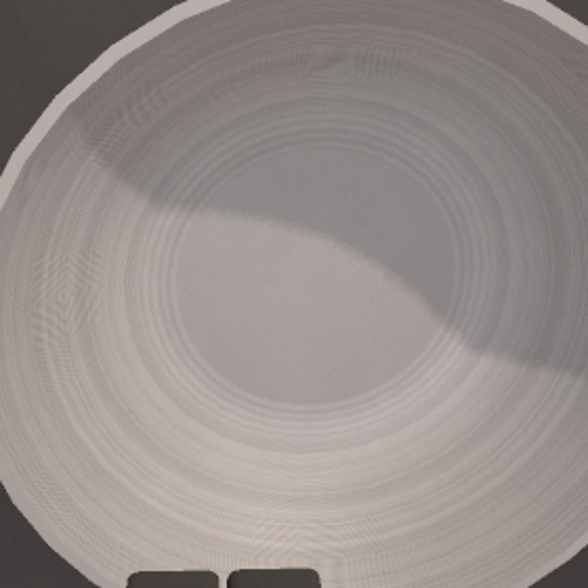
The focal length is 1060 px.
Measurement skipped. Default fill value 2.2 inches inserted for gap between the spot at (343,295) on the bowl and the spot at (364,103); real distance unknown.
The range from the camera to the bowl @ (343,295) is 11 inches.
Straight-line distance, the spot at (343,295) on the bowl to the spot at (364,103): 2 inches.
